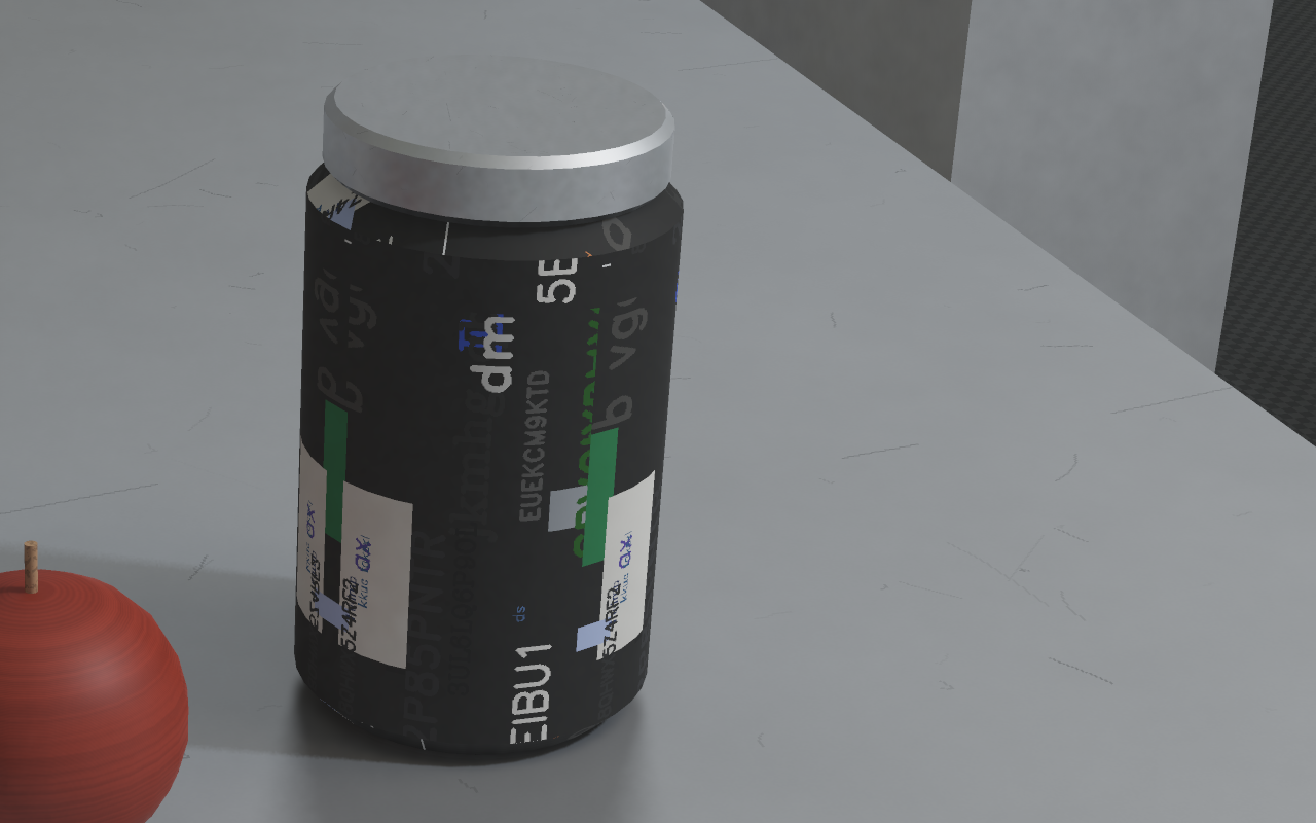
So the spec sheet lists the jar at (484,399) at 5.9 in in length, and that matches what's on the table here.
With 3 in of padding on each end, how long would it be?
11.9 in

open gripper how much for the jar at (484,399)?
3 in

